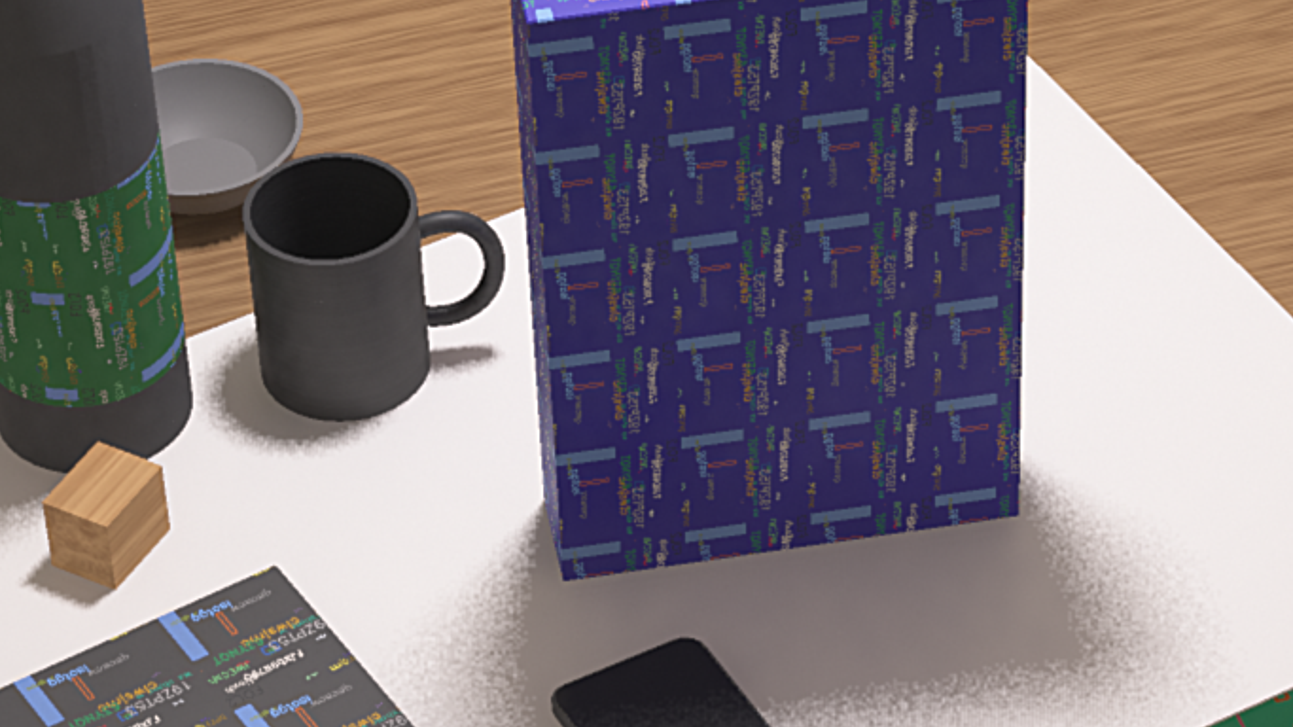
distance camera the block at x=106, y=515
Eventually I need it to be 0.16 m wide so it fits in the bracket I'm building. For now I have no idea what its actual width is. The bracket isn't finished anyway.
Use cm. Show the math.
True span ≈ 6.0 cm
Edge pixels: (60, 567), (152, 464)
Apparent span = sqrt((152 - 60)^2 + (567 - 464)^2) = 138 px
Focal length ≈ 5380 px
Depth = focal length * true span / apparent span = 5380 * 6.0 / 138 = 233.9 cm
